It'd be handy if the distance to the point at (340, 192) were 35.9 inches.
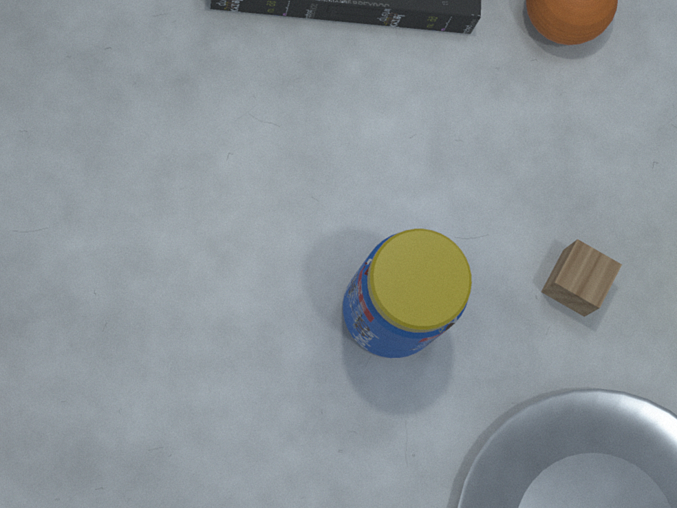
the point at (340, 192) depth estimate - 40.9 inches.
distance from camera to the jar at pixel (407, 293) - 35.9 inches.
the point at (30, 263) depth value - 39.3 inches.
